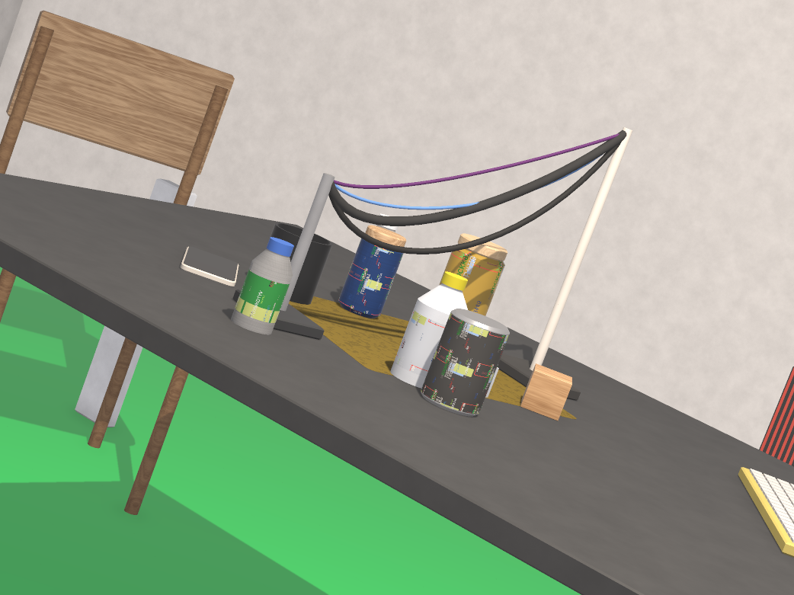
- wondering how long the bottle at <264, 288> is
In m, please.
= 0.11
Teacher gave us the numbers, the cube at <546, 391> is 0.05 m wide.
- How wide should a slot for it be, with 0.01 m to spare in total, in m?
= 0.06
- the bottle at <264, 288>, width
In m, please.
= 0.05
